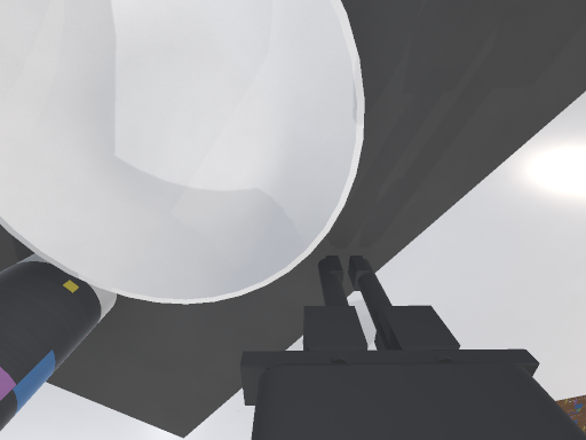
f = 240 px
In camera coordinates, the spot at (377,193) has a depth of 14.1 cm.
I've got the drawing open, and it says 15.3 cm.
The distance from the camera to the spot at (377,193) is 15.3 cm.
